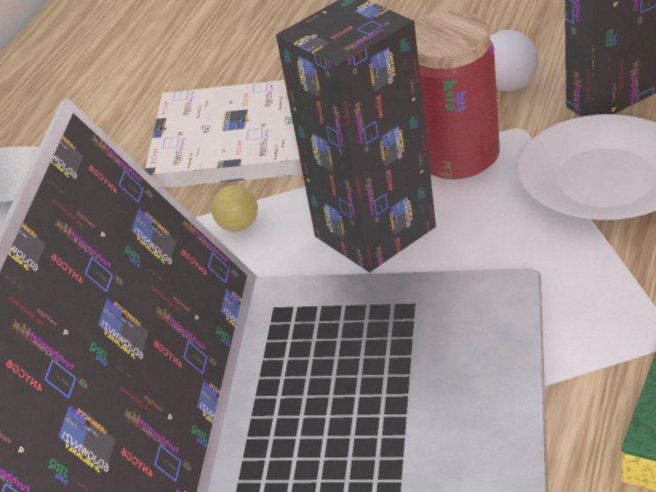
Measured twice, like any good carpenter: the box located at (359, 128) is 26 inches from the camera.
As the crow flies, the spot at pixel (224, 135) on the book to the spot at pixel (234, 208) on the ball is 3.9 inches.
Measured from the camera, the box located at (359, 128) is 26 inches away.
